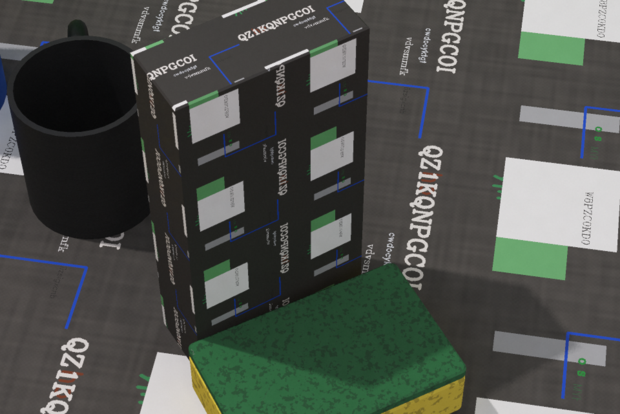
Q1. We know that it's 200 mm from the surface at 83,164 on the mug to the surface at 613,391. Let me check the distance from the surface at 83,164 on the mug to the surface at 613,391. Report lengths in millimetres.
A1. 200 millimeters, going by the figure you gave.

